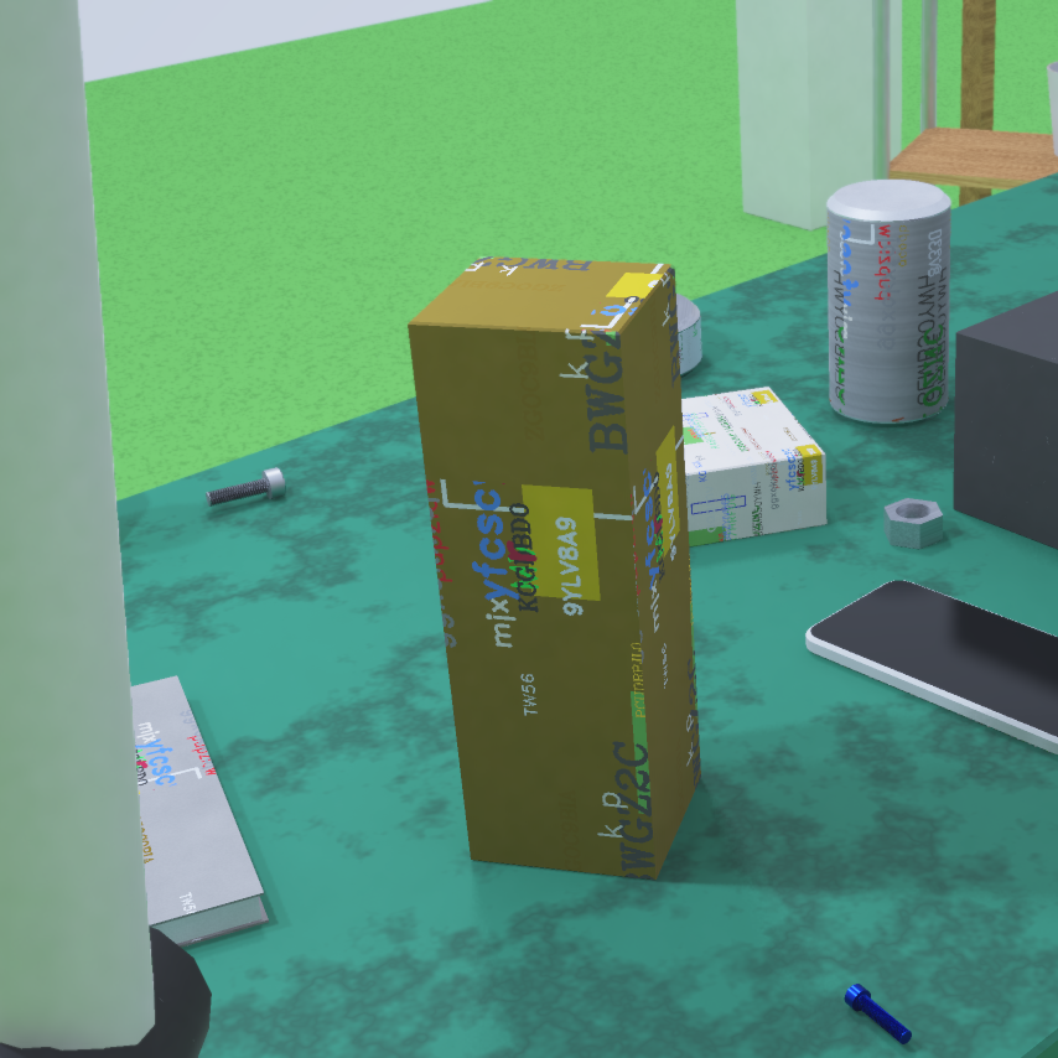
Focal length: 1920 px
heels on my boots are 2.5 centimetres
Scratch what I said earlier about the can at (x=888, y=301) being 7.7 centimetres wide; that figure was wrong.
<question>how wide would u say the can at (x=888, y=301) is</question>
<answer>My estimate is 6.4 centimetres.</answer>
